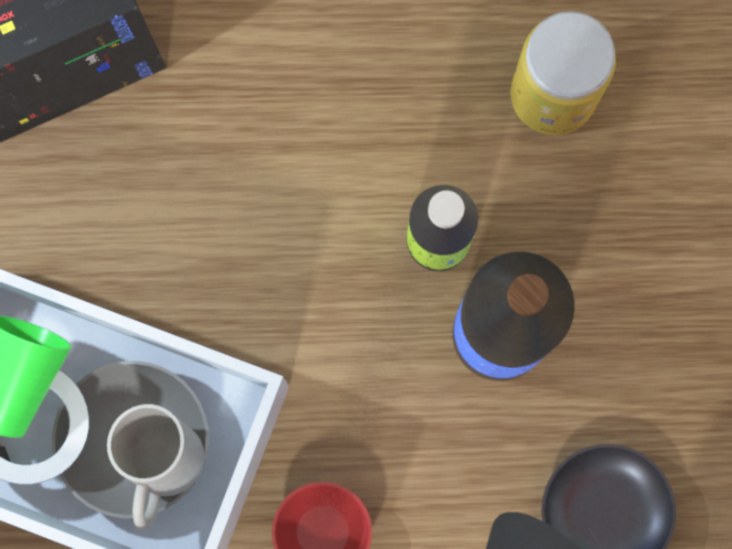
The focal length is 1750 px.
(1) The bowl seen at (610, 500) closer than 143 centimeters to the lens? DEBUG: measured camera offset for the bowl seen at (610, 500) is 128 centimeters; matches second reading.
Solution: Yes.
